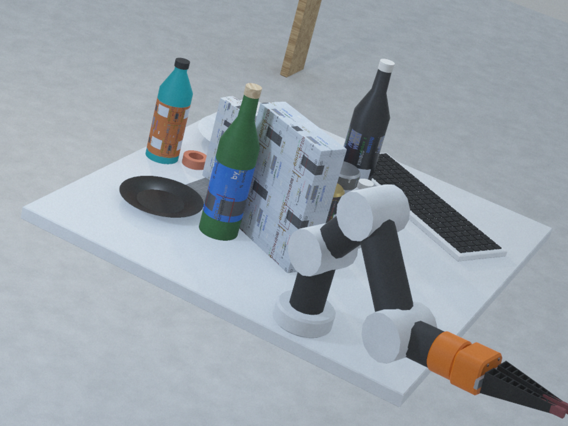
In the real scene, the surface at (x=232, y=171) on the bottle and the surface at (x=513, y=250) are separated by 0.67m, point to point.
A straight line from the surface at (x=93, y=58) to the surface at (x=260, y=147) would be 2.61m long.
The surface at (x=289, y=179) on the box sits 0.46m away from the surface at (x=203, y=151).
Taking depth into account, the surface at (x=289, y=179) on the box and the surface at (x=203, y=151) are 0.46m apart.
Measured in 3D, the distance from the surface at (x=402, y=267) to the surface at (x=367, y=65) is 3.6m.
